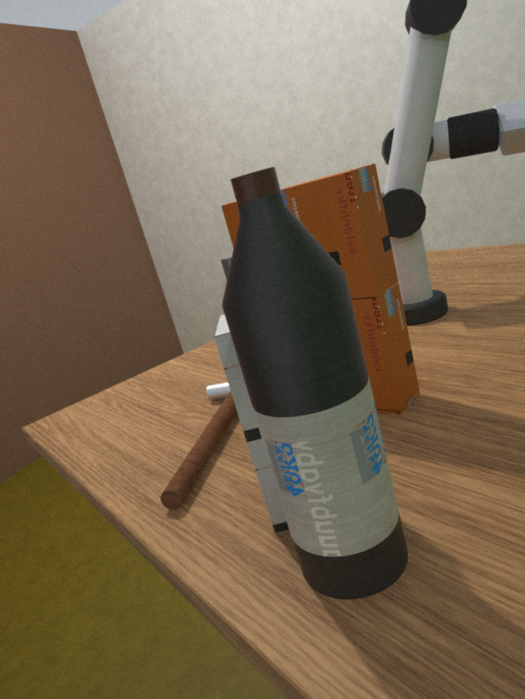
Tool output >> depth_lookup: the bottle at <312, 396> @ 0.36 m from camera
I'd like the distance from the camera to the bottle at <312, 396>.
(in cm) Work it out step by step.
Depth ≈ 36.0 cm, as given
Answer: 36.0 cm
